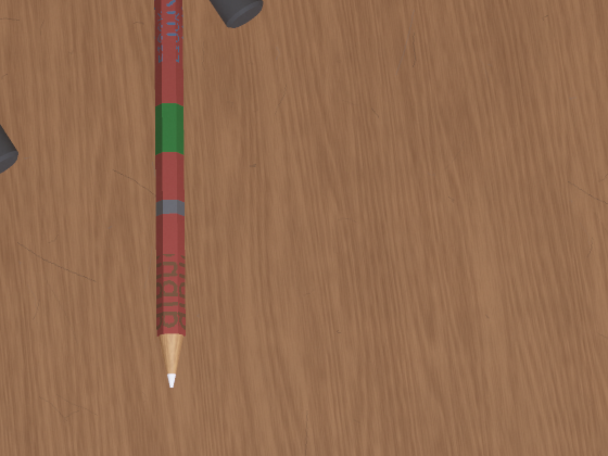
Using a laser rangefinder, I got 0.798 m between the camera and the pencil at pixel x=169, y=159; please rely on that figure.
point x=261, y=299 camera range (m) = 1.813
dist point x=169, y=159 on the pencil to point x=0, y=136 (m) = 0.049
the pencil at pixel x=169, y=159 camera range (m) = 0.798
